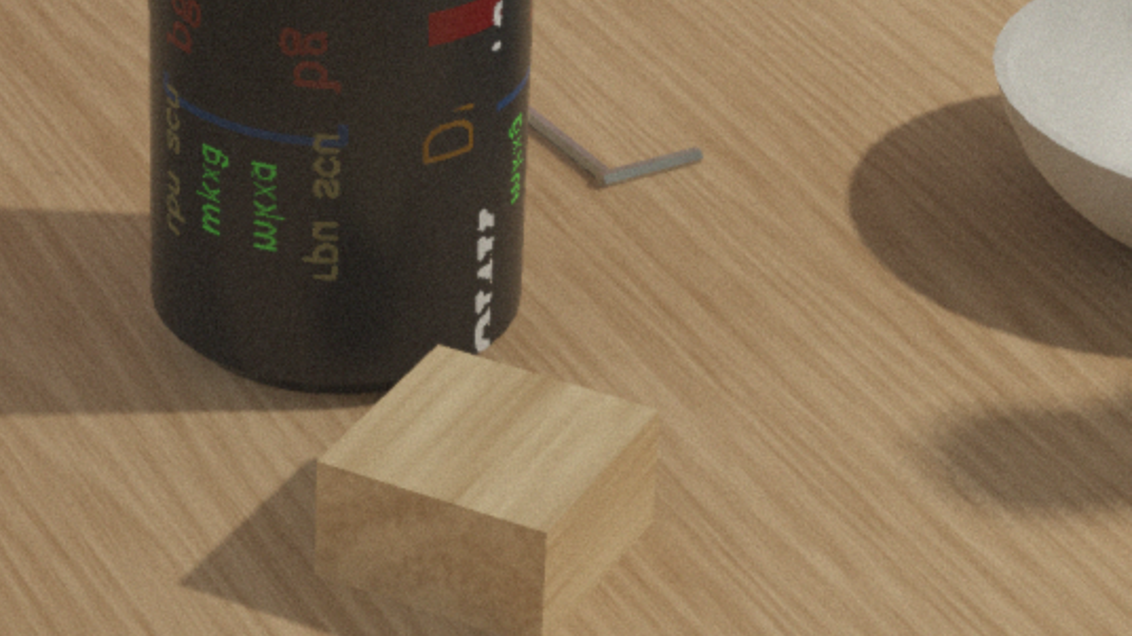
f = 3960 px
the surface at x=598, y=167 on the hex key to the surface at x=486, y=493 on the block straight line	17cm.
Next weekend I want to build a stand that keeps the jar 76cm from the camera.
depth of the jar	77cm.
